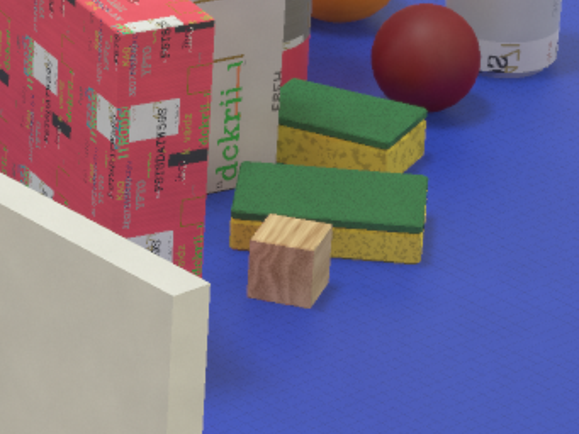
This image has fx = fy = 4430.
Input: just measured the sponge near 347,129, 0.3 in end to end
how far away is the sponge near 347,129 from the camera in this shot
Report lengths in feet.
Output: Around 8.5ft.
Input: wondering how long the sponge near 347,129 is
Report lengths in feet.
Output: Roughly 0.3ft. The 0.3 in figure must have the wrong number or unit.
